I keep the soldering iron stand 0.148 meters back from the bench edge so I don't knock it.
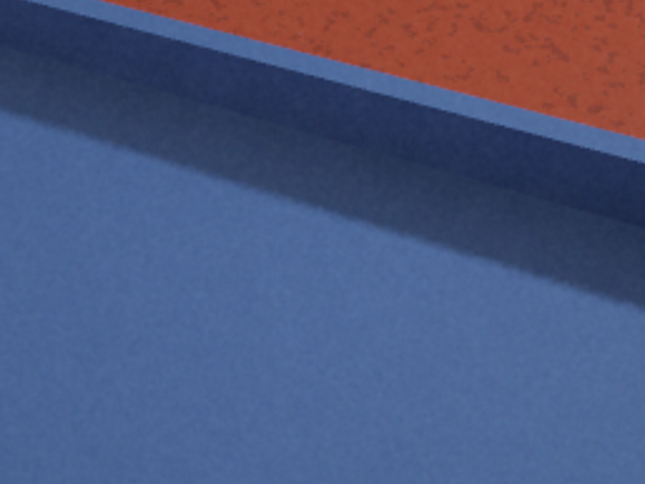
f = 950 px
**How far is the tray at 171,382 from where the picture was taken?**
The camera is separated from the tray at 171,382 by 0.171 meters.

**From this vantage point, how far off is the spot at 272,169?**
The spot at 272,169 is at a depth of 0.198 meters.

